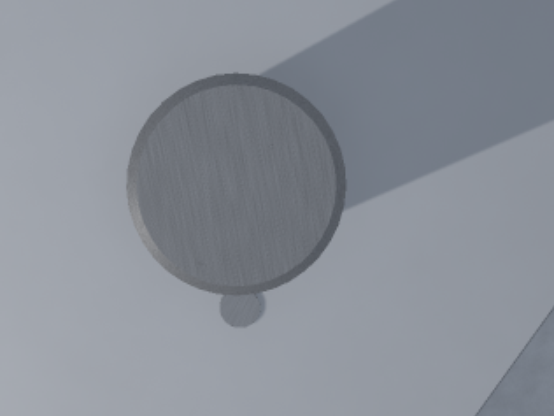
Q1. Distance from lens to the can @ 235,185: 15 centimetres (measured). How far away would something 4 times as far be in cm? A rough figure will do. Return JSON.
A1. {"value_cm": 60}

